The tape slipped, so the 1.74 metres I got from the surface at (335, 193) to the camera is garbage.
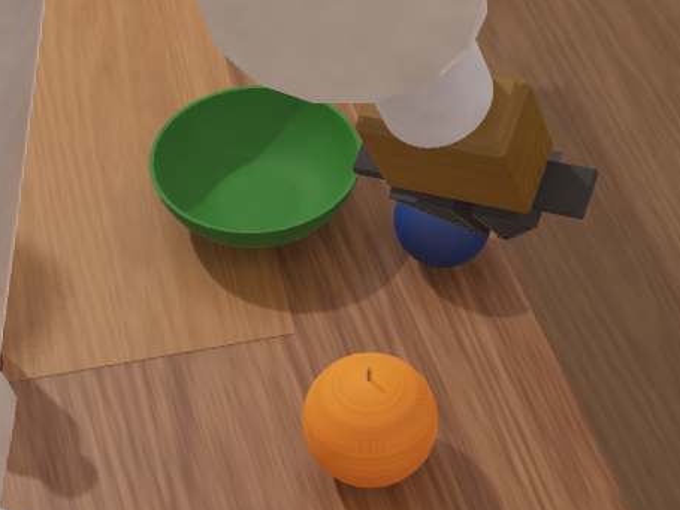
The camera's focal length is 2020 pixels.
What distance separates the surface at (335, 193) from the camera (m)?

about 1.41 metres

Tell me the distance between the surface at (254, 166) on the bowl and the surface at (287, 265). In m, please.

about 0.1 metres

